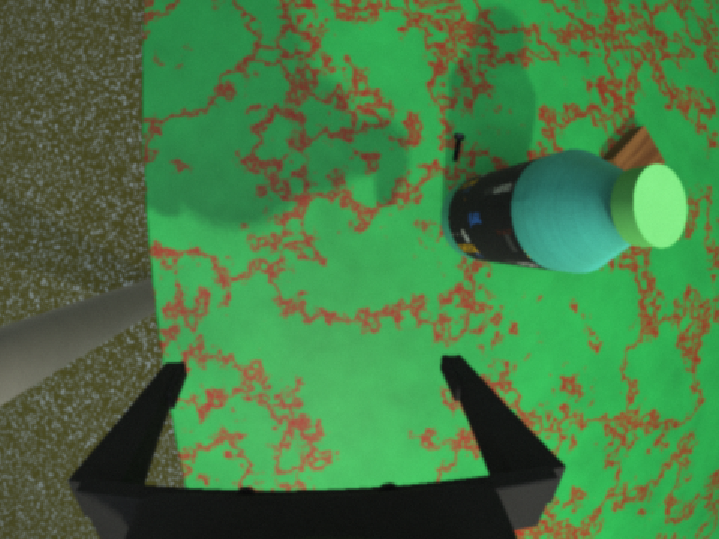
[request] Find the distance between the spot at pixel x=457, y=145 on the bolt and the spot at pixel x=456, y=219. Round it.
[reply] 6 cm
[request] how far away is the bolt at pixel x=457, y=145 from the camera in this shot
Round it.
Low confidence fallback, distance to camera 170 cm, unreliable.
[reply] 30 cm
